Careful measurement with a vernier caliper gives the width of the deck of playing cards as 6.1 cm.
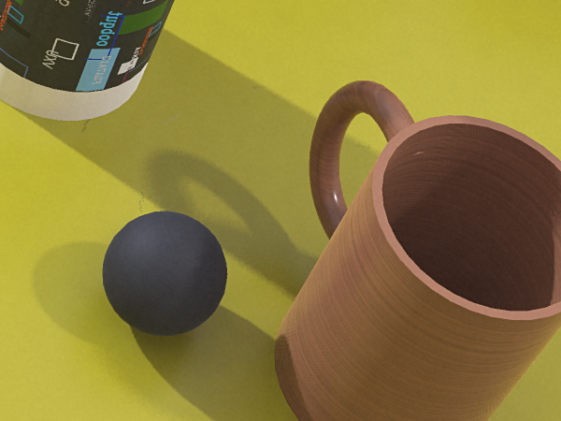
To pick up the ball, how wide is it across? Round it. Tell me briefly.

I'd put it at 4 cm.

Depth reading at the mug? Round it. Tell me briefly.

The depth is 63 cm.

